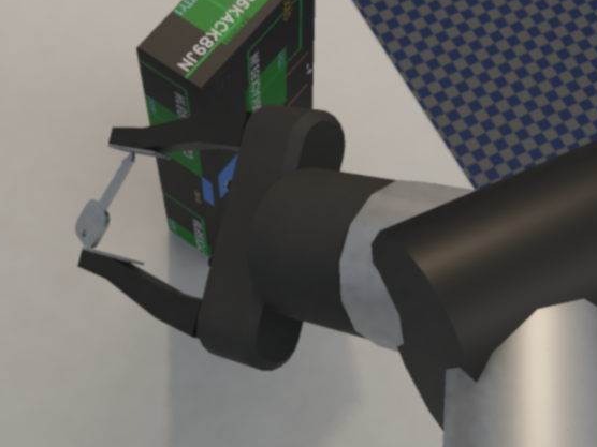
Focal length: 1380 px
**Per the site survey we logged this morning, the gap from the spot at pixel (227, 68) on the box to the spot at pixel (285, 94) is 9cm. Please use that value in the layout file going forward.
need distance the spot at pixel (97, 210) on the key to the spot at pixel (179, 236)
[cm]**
14cm

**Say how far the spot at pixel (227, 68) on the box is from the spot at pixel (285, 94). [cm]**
I get 9cm.

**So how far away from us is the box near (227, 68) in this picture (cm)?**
63cm.

